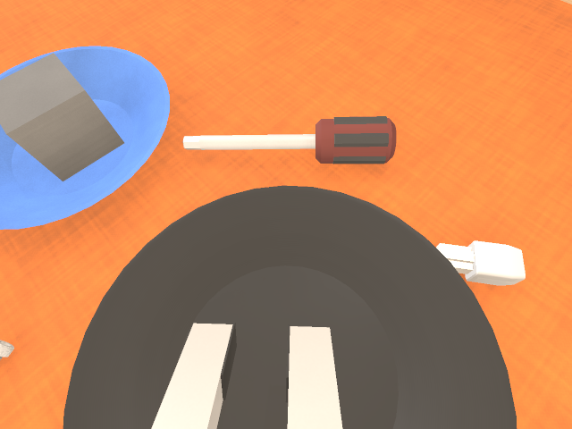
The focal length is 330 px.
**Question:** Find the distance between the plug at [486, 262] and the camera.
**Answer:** 15.4 centimeters

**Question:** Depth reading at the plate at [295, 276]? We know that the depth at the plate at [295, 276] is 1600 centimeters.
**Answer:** I think there's been a mix-up: it looks like 16.7 centimeters, not 1600 centimeters.

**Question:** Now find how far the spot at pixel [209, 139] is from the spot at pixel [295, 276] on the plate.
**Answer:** 9.3 centimeters

